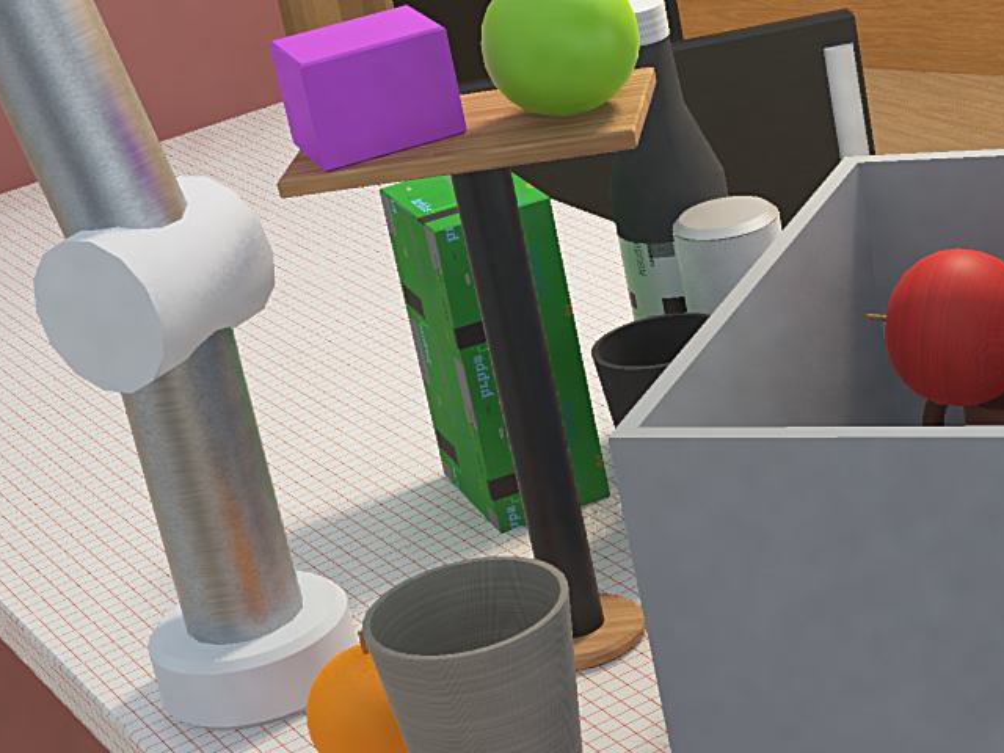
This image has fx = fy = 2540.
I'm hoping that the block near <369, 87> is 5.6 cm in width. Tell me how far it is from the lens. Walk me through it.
Actual span ≈ 7.3 cm
Edge pixels: (286, 110), (452, 65)
Apparent span = √((452 − 286)² + (110 − 65)²) = 172 px
Depth = focal length × actual span ÷ apparent span = 2540 × 7.3 ÷ 172 = 107.8 cm
